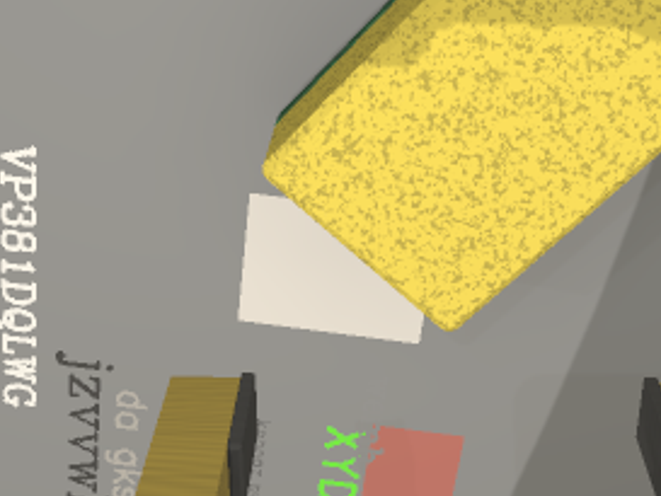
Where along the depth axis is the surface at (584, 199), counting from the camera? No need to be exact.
about 24 cm

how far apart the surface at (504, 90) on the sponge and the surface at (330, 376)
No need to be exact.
about 10 cm

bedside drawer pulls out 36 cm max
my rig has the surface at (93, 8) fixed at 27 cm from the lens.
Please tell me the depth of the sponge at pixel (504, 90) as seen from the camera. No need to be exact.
about 24 cm

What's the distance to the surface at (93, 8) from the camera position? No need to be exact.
27 cm

